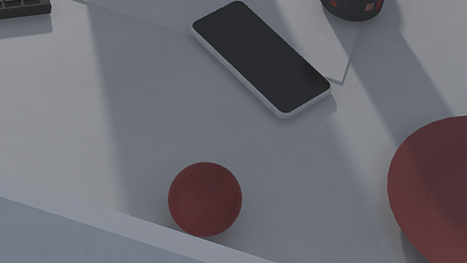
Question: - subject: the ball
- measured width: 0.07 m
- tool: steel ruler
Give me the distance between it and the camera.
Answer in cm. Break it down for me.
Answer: Real size ≈ 7.0 cm, as given
Edges: (175, 221), (234, 176)
Apparent size = √((234 − 175)² + (221 − 176)²) = 74 px
Focal length ≈ 1610 px
Depth = focal length × real size / apparent size = 1610 × 7.0 / 74 = 152.3 cm
